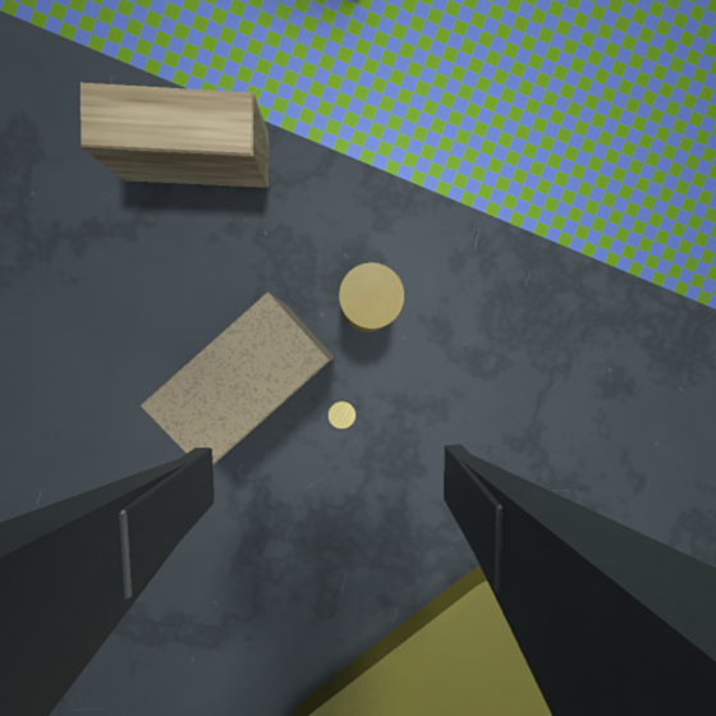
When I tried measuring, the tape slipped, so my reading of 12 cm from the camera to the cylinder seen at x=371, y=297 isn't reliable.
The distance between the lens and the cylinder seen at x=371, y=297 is 15 cm.
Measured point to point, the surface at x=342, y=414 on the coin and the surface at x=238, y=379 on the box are 8 cm apart.
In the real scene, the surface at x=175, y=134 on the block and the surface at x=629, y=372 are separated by 34 cm, point to point.
